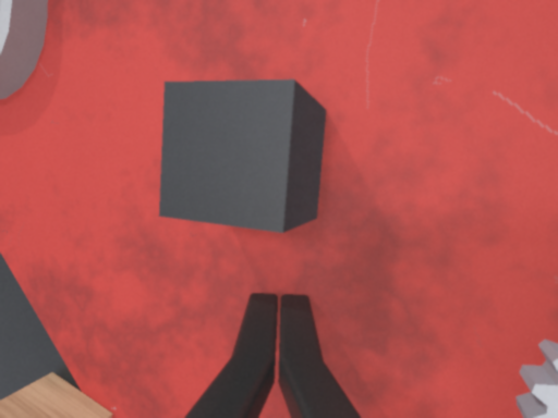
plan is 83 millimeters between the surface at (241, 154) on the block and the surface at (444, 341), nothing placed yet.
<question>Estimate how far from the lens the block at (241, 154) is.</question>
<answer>87 millimeters</answer>
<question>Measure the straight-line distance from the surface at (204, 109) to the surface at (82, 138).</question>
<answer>91 millimeters</answer>
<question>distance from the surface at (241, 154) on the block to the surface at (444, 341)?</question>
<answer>85 millimeters</answer>
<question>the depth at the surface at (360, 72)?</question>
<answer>111 millimeters</answer>
